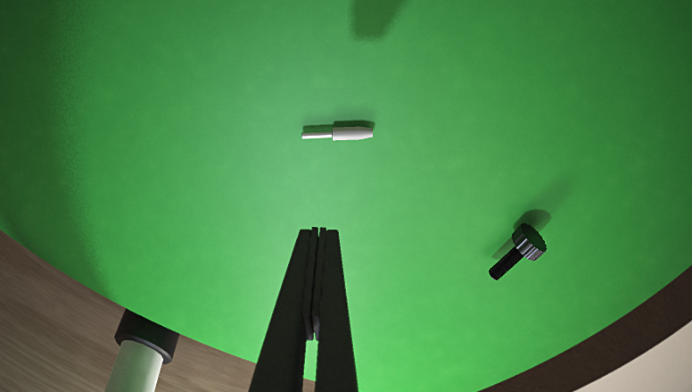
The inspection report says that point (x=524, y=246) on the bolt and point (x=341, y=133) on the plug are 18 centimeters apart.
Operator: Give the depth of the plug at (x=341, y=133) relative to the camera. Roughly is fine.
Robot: about 22 centimeters
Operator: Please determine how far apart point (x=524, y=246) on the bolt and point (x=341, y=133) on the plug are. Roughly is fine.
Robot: 18 centimeters
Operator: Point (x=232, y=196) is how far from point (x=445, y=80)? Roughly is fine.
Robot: about 18 centimeters
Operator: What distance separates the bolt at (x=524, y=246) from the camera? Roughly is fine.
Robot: about 26 centimeters
